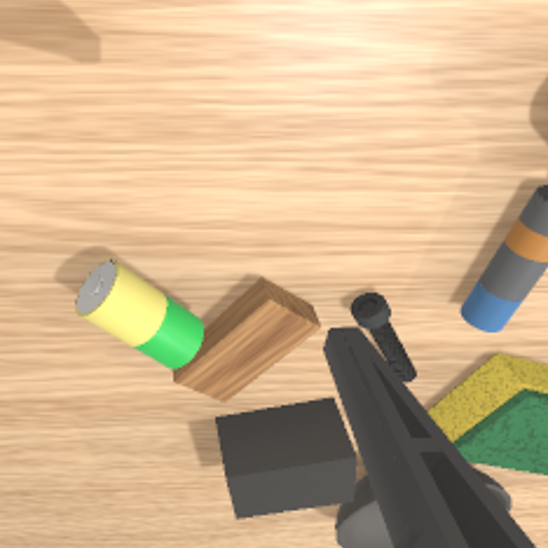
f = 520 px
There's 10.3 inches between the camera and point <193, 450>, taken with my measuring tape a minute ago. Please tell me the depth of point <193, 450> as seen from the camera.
10.3 inches

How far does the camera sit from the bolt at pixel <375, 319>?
7.9 inches

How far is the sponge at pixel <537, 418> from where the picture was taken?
9.8 inches

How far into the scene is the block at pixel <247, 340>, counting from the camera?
7.6 inches

